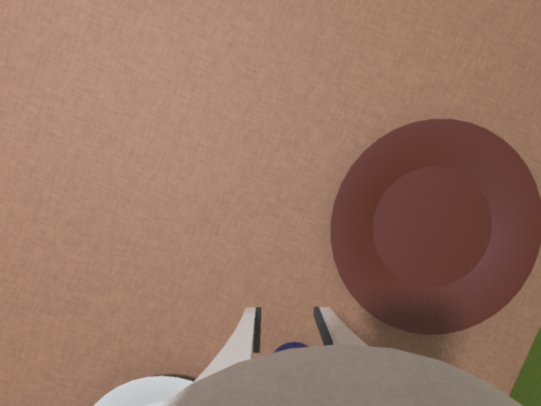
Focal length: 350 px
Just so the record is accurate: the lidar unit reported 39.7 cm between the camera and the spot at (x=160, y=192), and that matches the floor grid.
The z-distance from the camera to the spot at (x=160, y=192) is 39.7 cm.
